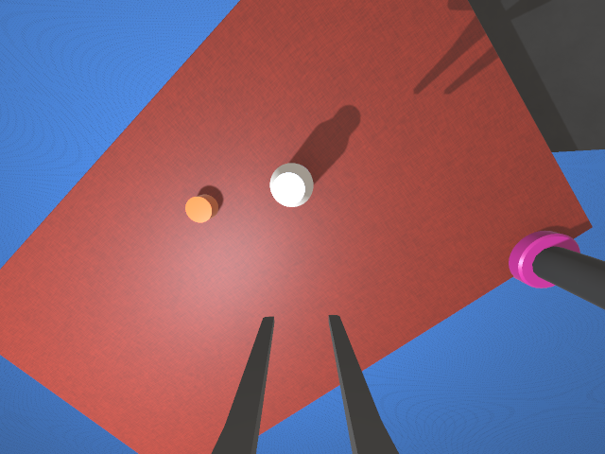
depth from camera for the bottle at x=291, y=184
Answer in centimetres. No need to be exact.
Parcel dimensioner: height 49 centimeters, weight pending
21 centimeters.
